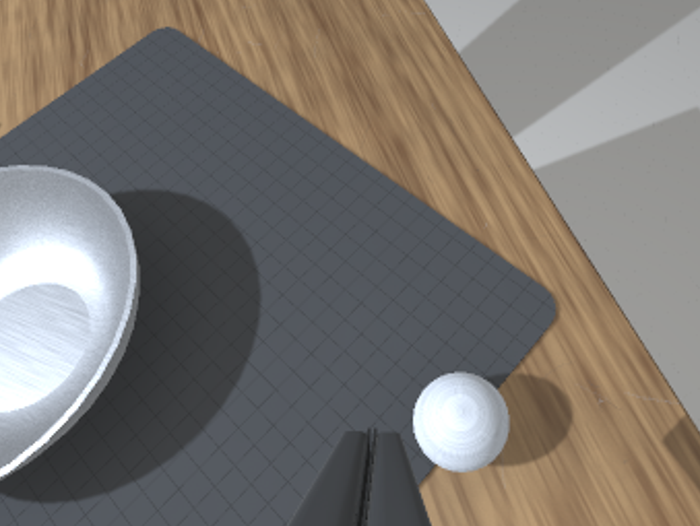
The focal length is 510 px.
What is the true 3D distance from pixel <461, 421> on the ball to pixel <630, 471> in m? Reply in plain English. The straight-line distance between pixel <461, 421> on the ball and pixel <630, 471> is 0.091 metres.
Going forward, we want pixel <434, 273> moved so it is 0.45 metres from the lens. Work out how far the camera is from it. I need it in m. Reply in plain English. Pixel <434, 273> is at a depth of 0.282 metres.
